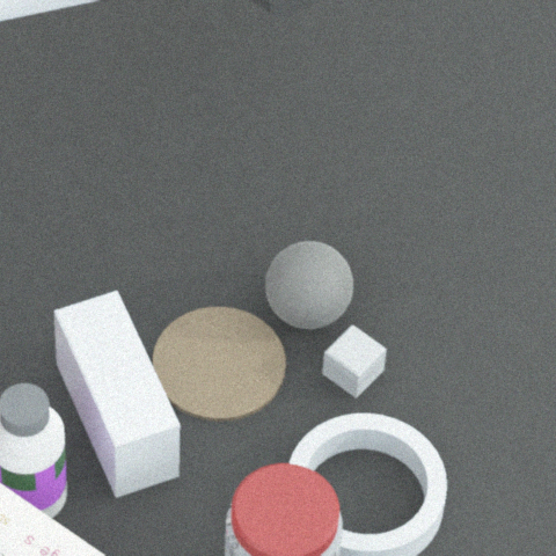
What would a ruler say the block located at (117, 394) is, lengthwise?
Approx. 0.12 meters
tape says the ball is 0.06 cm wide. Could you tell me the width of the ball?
About 0.06 meters, going by the photo. Is 0.06 cm a typo?
